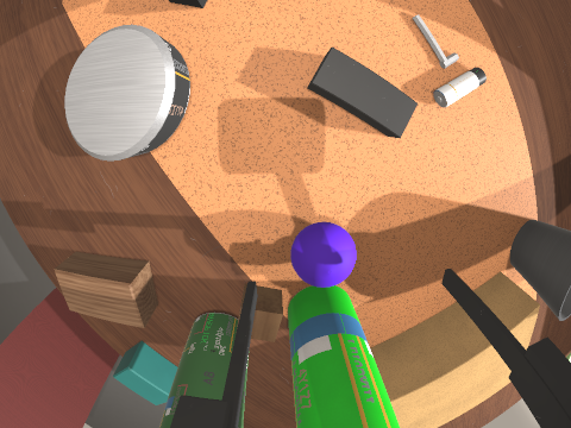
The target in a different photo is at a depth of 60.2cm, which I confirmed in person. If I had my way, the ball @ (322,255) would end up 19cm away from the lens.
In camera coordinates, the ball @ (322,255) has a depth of 14.4cm.
